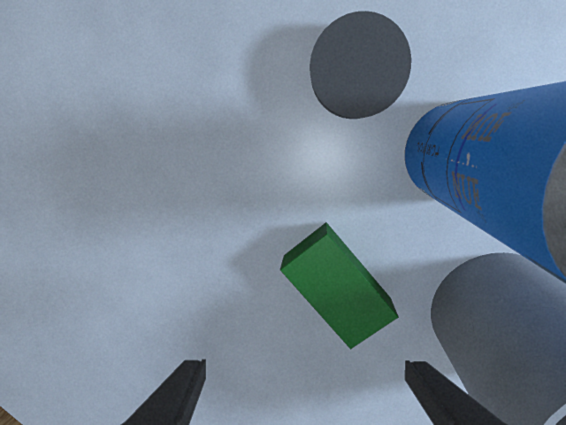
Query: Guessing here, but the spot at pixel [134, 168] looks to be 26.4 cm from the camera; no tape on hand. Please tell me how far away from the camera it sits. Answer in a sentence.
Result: Seen from the camera, the spot at pixel [134, 168] lies at a depth of 21.6 cm.
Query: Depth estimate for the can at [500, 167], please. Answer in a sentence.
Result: The distance between the lens and the can at [500, 167] is 9.2 cm.
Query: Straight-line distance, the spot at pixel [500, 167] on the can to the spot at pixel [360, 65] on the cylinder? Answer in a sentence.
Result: A string stretched from the spot at pixel [500, 167] on the can to the spot at pixel [360, 65] on the cylinder would measure 9.7 cm.
